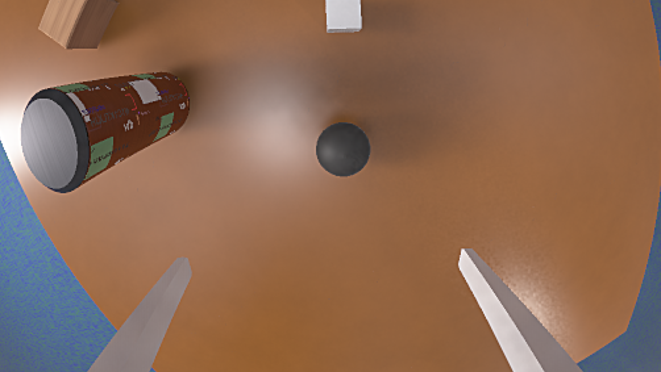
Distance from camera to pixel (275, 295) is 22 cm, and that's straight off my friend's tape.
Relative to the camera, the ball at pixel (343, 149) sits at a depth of 15 cm.
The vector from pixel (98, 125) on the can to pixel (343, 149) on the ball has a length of 11 cm.
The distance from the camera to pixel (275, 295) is 22 cm.
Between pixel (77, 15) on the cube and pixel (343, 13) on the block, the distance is 14 cm.
